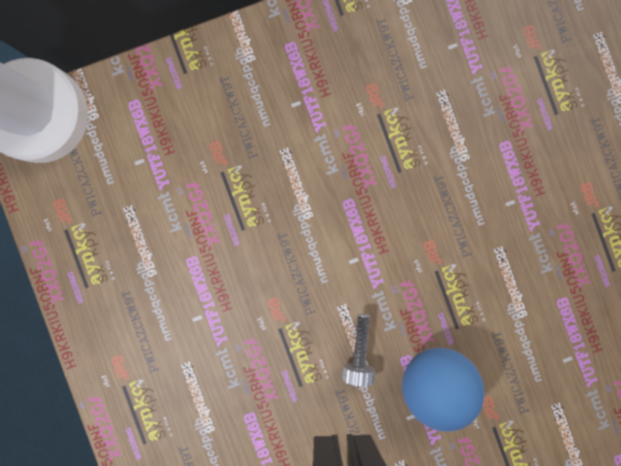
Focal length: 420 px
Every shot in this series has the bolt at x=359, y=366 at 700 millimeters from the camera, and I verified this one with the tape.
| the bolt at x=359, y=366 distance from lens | 700 millimeters. |
